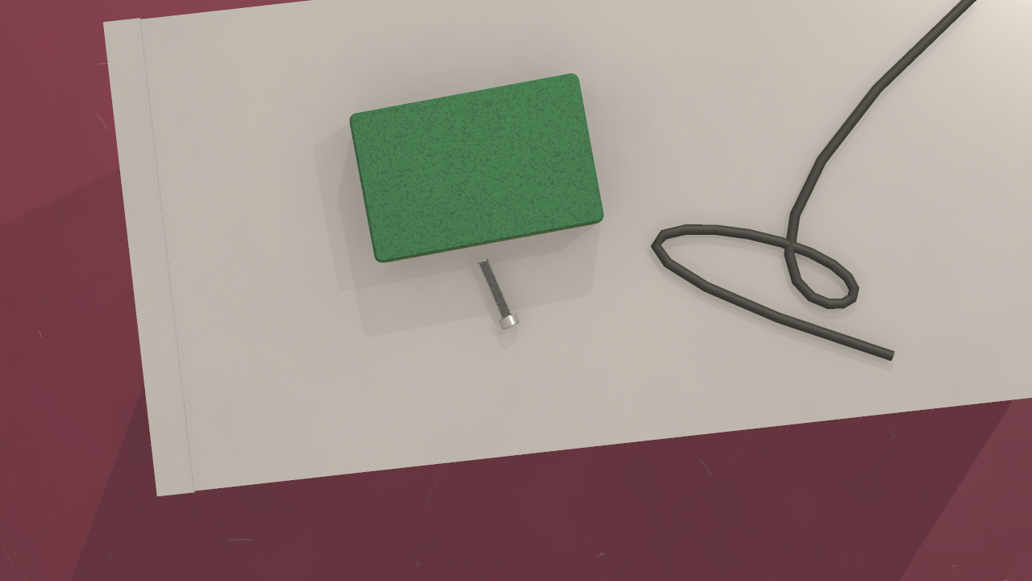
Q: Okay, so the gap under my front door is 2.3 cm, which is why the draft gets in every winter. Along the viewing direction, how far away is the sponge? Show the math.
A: Real size ≈ 6.0 cm
Edge pixels: (462, 94), (490, 243)
Apparent size = √((490 - 462)² + (243 - 94)²) = 152 px
Focal length ≈ 1950 px
Depth = focal length · real size / apparent size = 1950 · 6.0 / 152 = 77.0 cm
